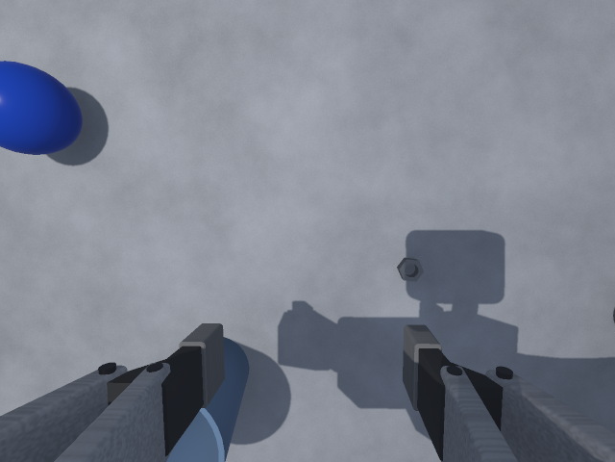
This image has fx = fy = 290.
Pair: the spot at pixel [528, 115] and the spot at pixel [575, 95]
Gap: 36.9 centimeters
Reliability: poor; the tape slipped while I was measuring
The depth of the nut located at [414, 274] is 21.2 centimeters.
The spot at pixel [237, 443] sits 24.1 centimeters from the camera.
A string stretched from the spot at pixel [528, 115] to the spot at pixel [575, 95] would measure 3.6 centimeters.
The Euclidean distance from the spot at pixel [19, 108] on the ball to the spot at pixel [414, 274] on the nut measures 27.3 centimeters.
